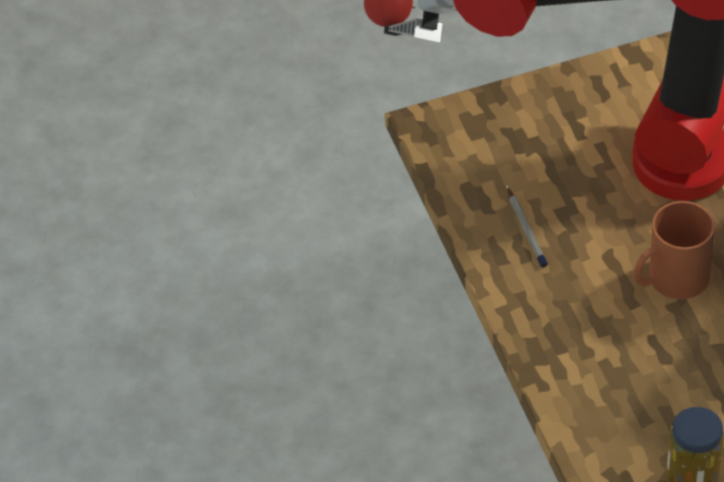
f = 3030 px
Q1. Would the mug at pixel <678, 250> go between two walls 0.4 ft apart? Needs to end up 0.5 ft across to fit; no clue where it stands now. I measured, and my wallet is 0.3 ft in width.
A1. Yes

